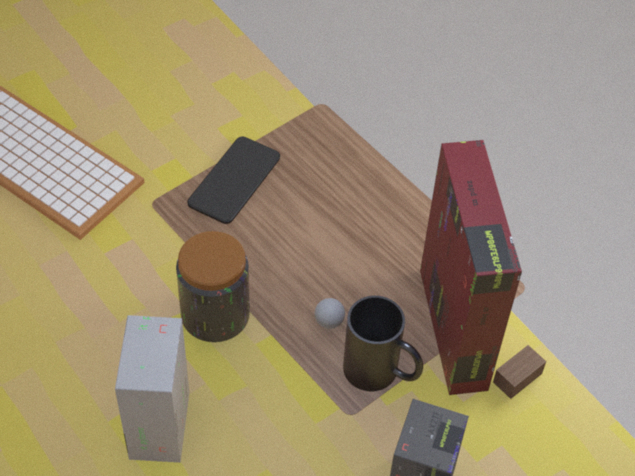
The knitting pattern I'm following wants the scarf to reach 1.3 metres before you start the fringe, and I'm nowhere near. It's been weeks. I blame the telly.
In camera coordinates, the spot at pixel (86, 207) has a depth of 1.7 metres.
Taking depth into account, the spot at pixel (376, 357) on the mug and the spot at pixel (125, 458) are 0.33 metres apart.
